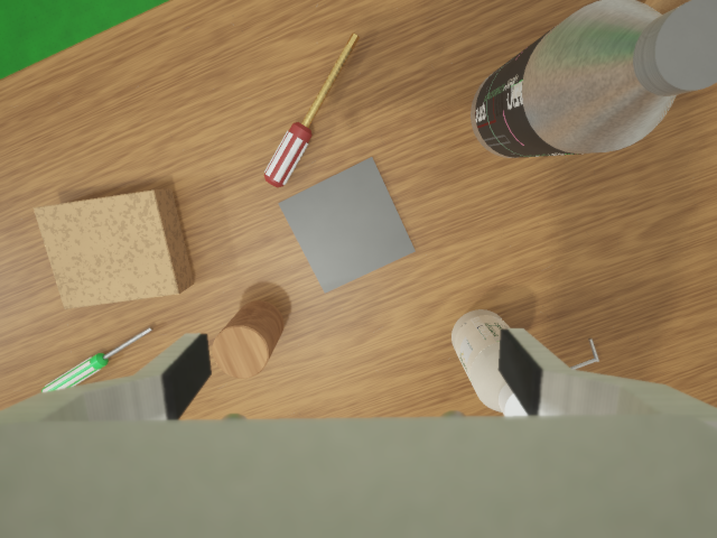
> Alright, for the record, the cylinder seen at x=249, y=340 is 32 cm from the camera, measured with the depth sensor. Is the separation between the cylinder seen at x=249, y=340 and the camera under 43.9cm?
Yep
